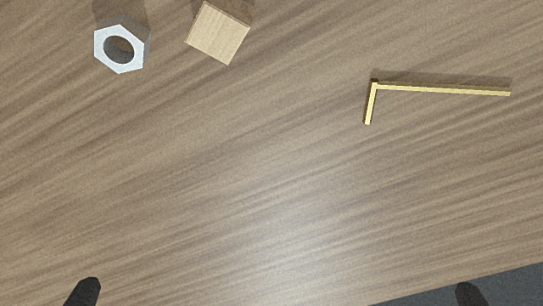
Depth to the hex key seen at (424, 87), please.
around 256 mm

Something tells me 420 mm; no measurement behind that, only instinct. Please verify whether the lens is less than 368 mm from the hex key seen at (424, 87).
yes

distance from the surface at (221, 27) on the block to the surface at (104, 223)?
around 206 mm

